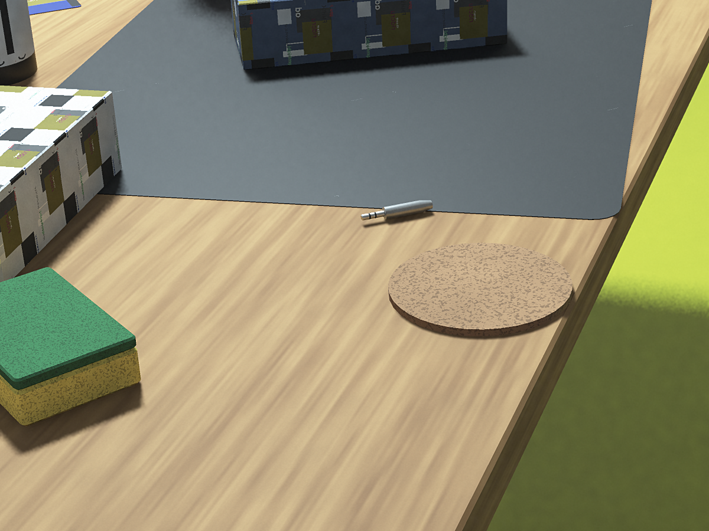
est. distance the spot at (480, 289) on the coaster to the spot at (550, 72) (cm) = 33.7
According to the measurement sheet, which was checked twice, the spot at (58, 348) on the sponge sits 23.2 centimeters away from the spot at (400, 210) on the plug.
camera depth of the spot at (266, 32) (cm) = 103.7
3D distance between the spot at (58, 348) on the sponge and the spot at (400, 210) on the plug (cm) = 23.2
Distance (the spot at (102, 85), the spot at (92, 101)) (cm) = 17.4
